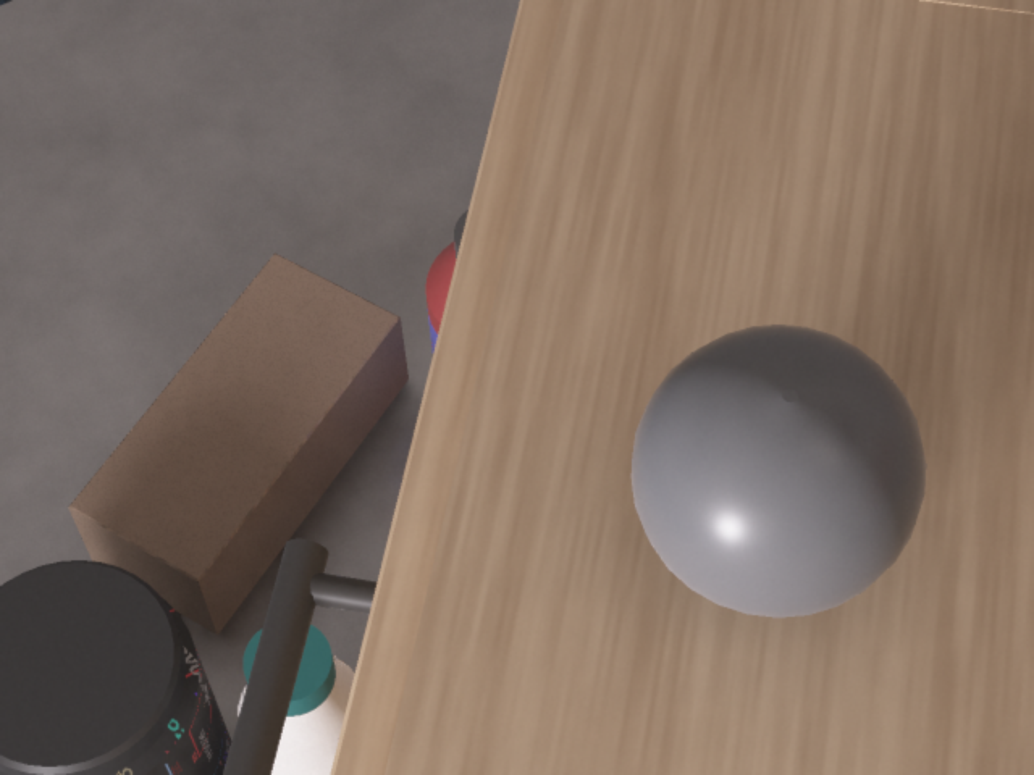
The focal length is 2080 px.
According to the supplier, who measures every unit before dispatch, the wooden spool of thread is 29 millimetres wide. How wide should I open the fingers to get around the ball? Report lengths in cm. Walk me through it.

Distance ≈ 39.3 cm
Endpoints: (632, 471), (924, 471)
Apparent size = 924 - 632 = 292 px
Physical size = distance × apparent size / focal length = 39.3 × 292 / 2080 = 5.5 cm
